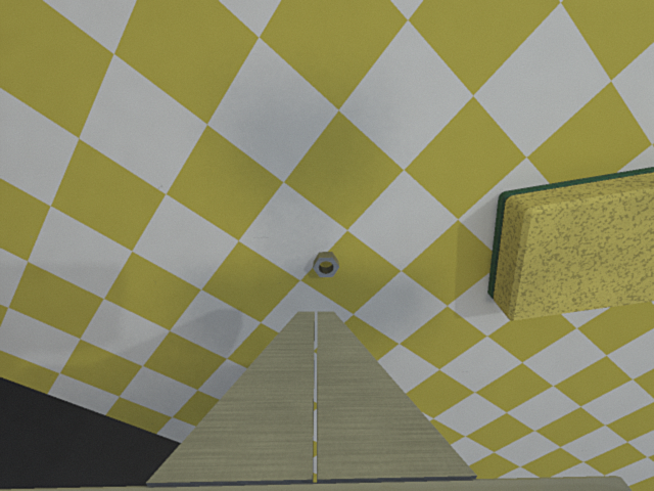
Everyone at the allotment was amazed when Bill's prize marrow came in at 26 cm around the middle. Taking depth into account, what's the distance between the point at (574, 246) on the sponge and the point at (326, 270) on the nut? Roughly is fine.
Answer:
12 cm
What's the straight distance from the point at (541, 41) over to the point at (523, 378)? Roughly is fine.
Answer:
22 cm
